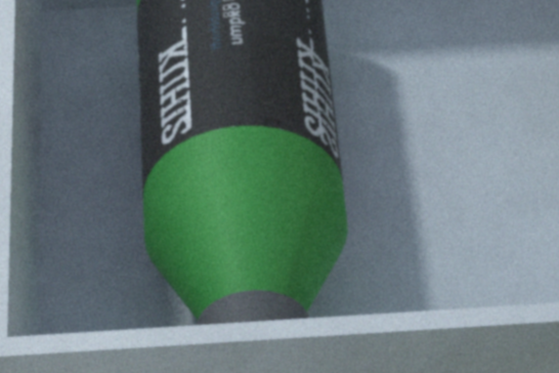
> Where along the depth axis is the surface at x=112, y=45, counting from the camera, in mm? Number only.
706
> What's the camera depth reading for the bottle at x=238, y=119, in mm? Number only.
606
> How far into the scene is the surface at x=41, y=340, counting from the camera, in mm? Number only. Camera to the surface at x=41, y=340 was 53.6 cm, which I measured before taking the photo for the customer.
536
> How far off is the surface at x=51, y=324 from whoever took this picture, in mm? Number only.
631
